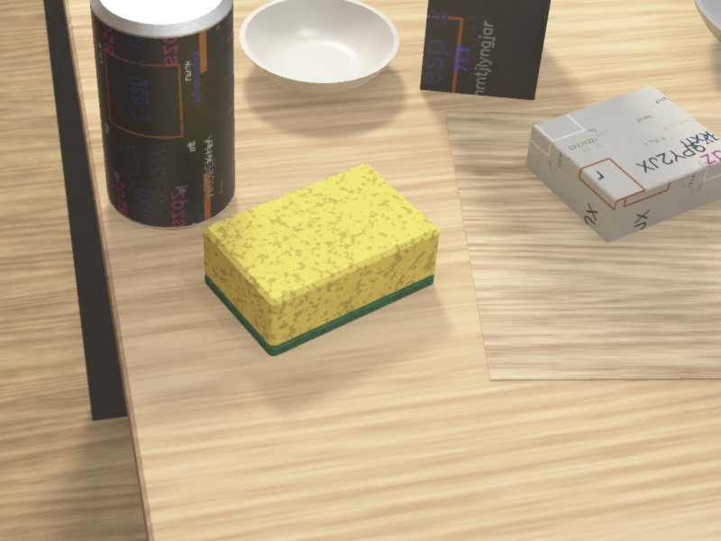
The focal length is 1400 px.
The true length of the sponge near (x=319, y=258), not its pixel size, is 10.3 centimetres.
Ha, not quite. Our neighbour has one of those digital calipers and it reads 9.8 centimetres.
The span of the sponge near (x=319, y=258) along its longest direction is 9.8 centimetres.
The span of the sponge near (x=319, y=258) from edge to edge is 6.6 centimetres.
